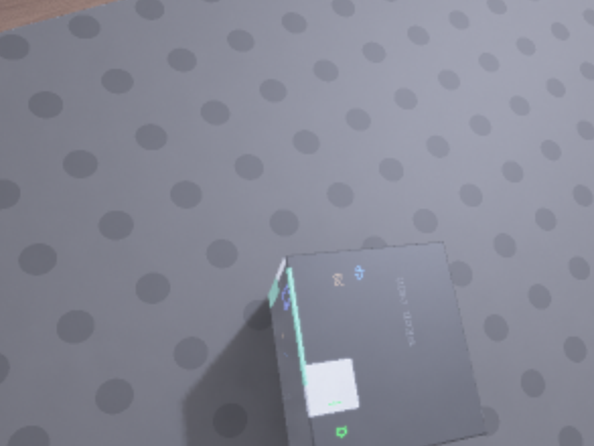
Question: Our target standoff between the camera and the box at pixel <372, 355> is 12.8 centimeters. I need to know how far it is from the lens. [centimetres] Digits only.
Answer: 21.6

